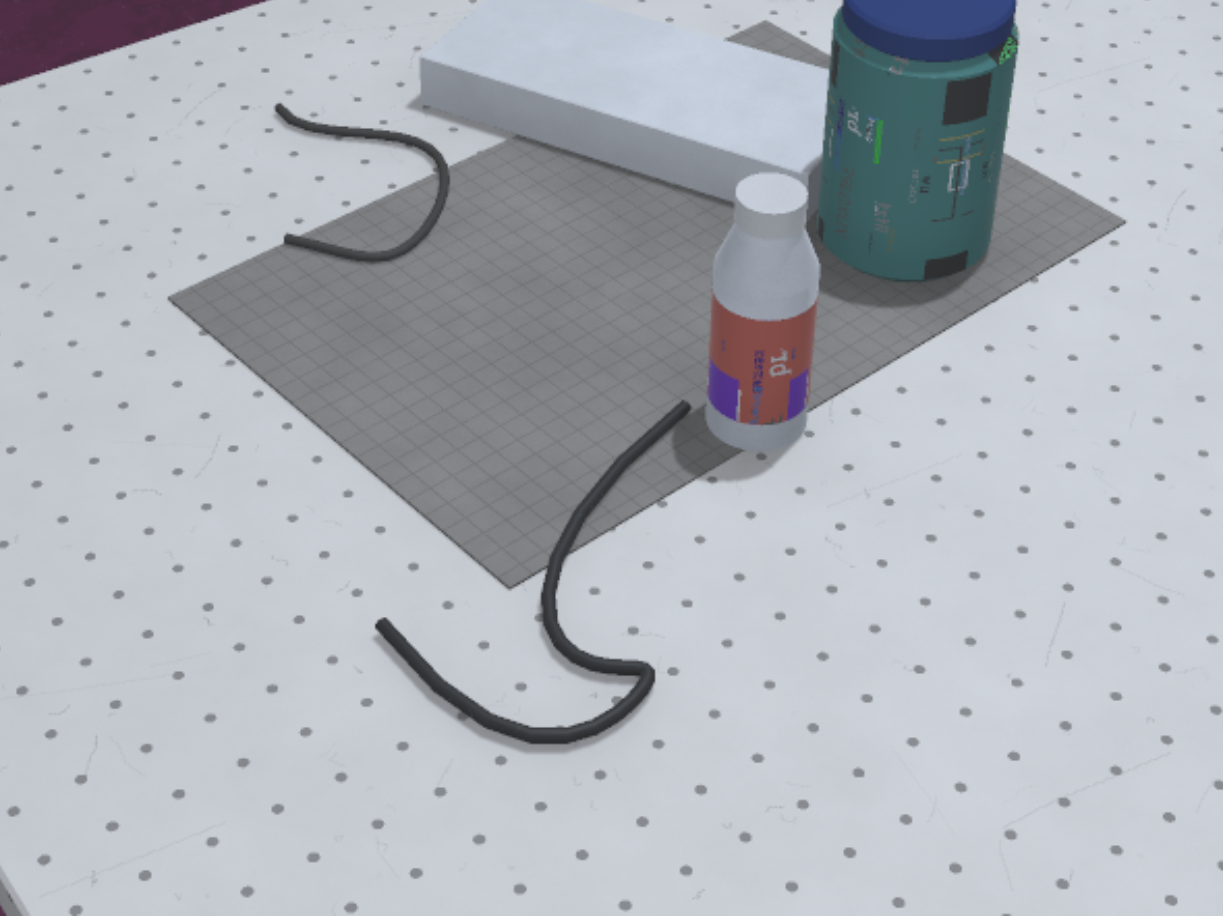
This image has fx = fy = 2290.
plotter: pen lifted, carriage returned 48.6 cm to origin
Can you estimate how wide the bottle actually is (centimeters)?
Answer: 4.4
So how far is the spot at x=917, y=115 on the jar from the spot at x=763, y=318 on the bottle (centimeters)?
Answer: 14.2
